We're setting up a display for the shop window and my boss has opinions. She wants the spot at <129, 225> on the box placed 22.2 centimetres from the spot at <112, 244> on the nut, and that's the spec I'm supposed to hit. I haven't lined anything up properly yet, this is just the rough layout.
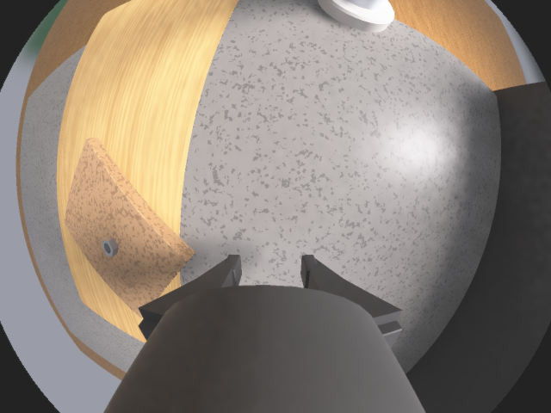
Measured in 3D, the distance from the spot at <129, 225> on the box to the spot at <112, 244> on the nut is 3.7 centimetres.
